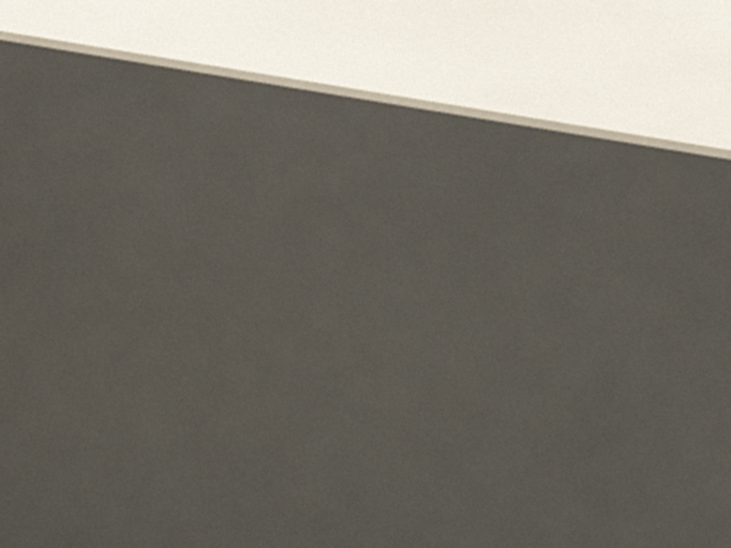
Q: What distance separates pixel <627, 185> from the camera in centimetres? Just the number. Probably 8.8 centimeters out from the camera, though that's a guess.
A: 54.5
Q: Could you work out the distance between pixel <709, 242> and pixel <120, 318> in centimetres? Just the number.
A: 7.6
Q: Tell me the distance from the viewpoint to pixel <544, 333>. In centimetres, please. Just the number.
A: 55.6
